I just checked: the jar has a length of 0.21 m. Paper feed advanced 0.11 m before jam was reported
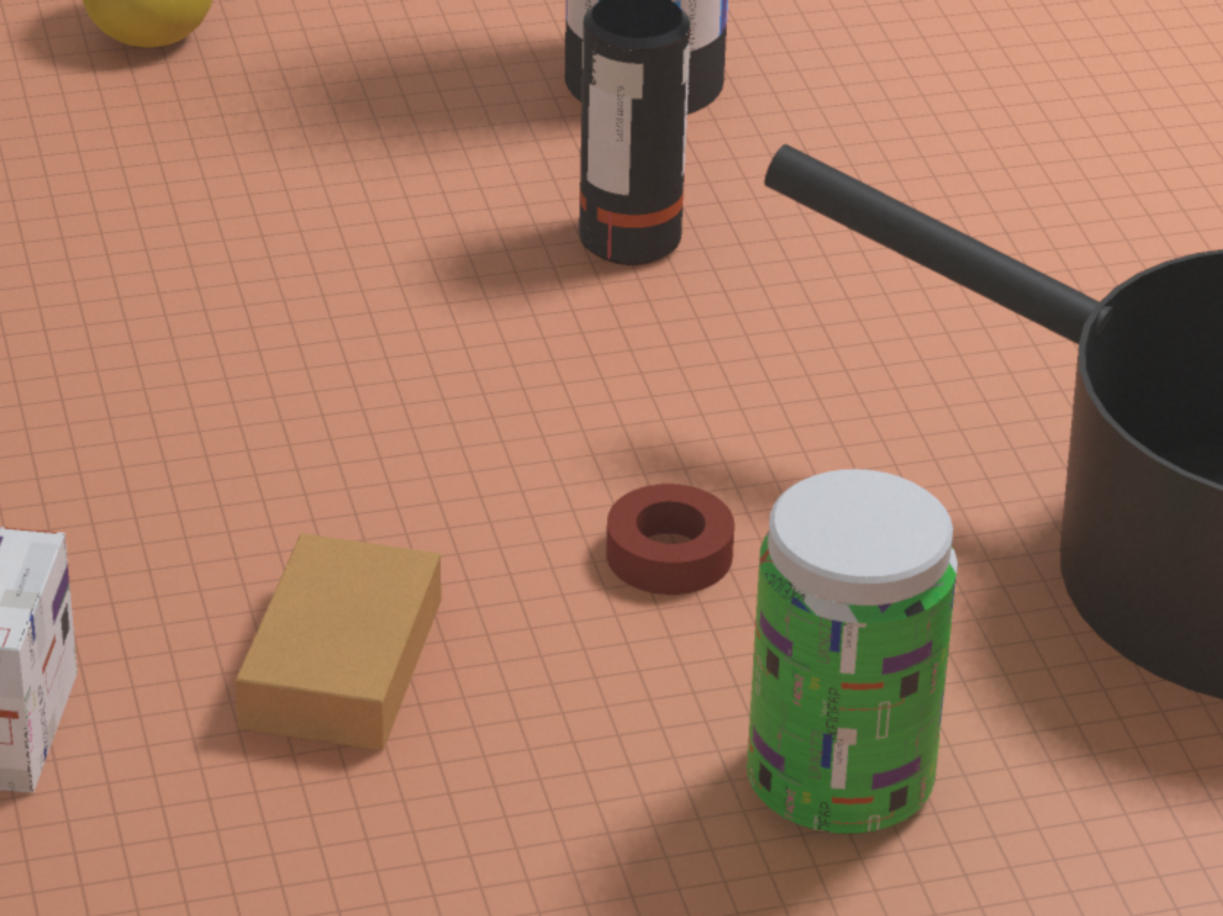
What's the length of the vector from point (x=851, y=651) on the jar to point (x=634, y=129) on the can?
About 0.59 m.
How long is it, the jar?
0.21 m.
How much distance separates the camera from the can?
About 2.5 m.
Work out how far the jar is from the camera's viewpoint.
About 2.04 m.
